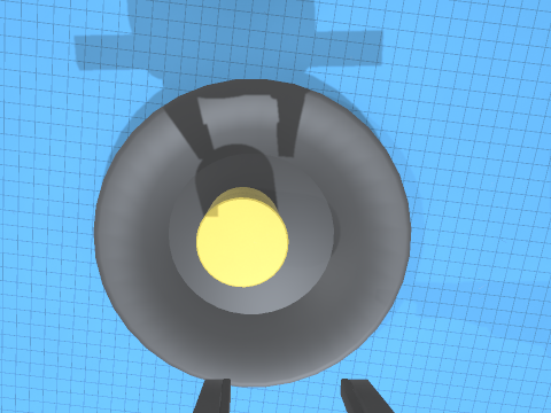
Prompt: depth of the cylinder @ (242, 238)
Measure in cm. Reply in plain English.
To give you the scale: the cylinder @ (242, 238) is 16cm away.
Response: The distance between the lens and the cylinder @ (242, 238) is 16cm.

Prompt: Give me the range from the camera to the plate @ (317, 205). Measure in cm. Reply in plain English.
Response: The plate @ (317, 205) is at a depth of 20.7cm.

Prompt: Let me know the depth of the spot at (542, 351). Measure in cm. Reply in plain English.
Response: Measured from the camera, the spot at (542, 351) is 23.8cm away.

